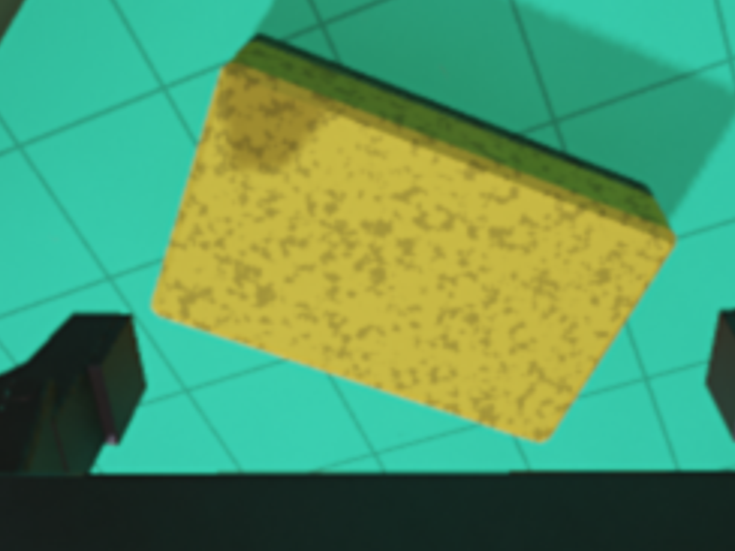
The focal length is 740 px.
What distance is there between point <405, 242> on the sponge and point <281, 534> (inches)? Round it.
4 inches.
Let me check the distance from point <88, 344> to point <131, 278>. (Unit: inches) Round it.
3 inches.
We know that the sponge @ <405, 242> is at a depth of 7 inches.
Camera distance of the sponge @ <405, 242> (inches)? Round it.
7 inches.
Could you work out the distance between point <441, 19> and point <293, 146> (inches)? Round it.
2 inches.
